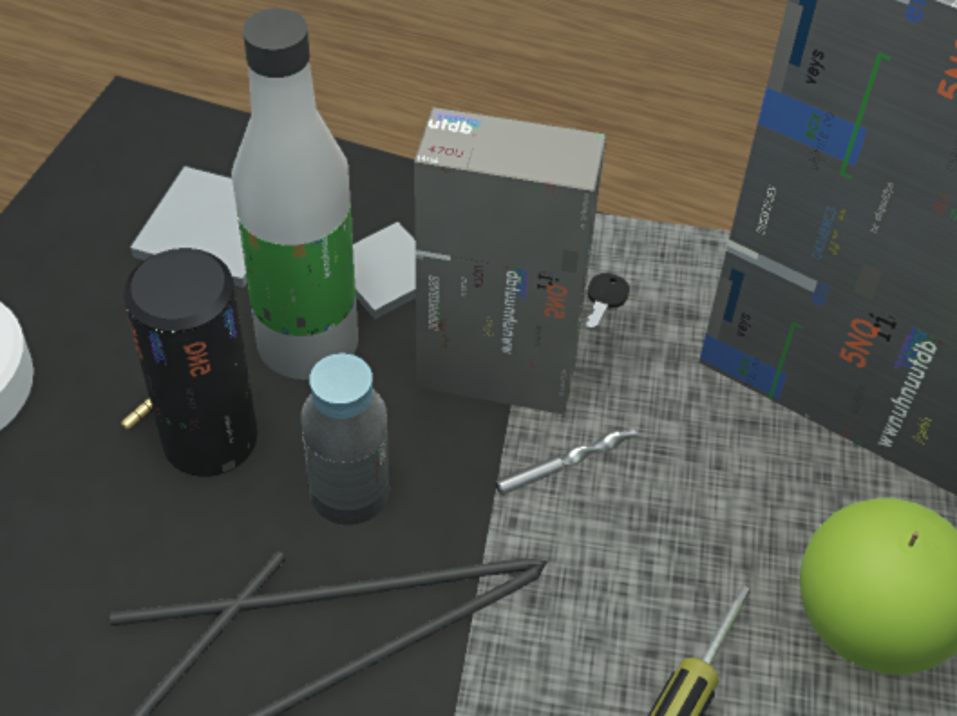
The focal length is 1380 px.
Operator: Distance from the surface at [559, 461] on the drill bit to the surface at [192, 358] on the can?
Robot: 8.3 inches
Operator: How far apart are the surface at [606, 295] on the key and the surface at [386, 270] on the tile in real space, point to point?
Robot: 5.3 inches
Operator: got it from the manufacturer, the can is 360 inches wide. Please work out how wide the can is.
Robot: About 2 inches, going by the photo. Is 360 inches a typo?
